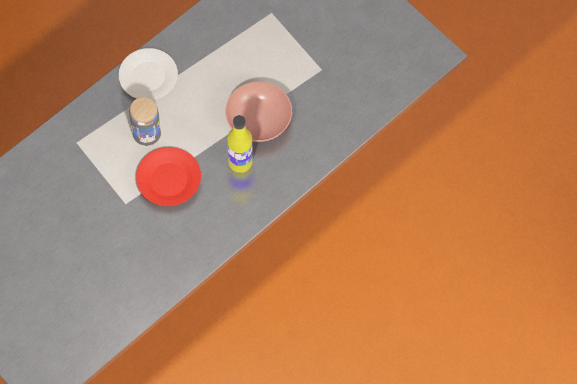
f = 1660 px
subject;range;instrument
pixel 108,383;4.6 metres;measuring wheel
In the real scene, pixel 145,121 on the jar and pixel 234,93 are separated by 0.3 metres, point to point.
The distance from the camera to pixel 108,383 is 4.6 metres.
